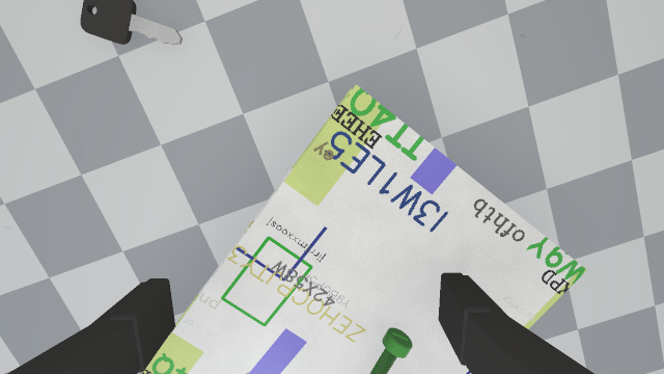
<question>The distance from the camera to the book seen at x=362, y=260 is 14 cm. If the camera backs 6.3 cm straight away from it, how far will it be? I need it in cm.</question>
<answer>20.3</answer>
